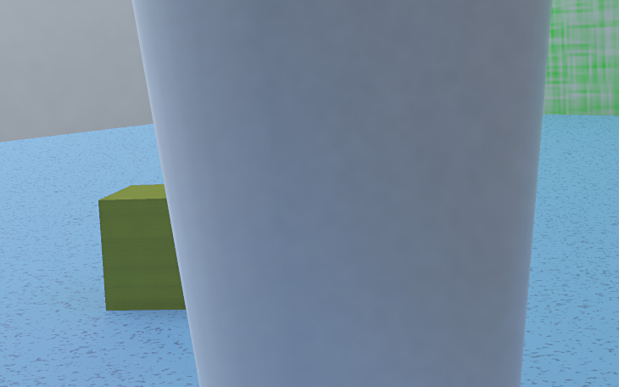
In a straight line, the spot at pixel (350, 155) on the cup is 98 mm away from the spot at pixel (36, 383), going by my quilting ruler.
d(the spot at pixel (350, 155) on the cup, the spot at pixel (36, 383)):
98 mm
